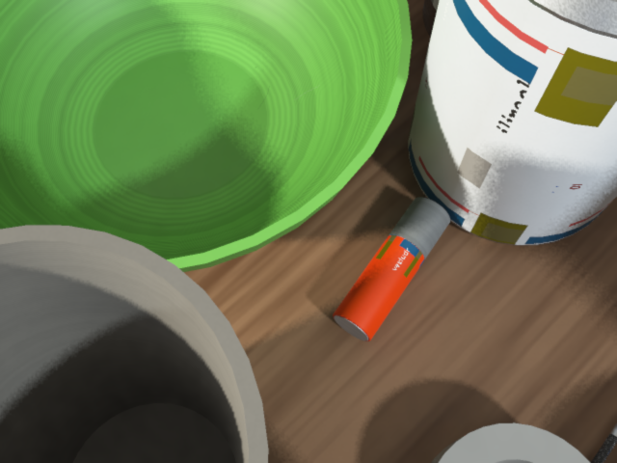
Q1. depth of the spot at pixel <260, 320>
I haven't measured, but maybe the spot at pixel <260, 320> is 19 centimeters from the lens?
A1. 21.4 centimeters.

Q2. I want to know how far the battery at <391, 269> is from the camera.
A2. 20.5 centimeters.

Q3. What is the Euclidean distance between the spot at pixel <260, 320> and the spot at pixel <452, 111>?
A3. 9 centimeters.

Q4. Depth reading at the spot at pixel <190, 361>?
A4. 14.9 centimeters.

